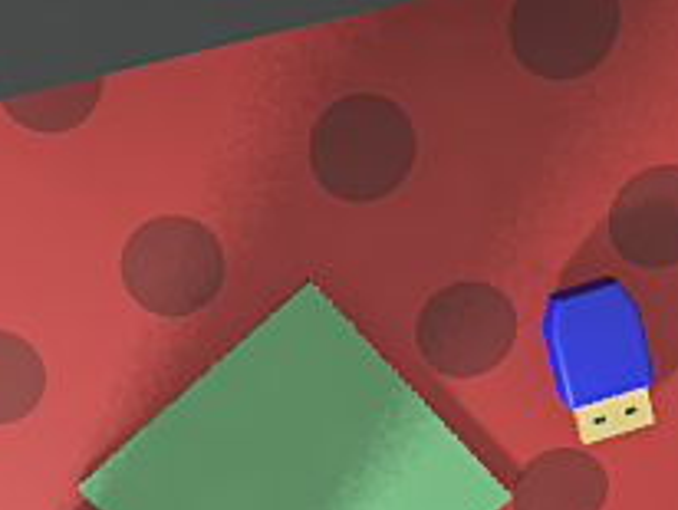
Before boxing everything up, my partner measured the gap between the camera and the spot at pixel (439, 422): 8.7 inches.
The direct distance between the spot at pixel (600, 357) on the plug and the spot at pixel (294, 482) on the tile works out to 2.5 inches.
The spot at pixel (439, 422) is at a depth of 8.7 inches.
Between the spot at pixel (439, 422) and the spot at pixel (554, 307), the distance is 1.3 inches.
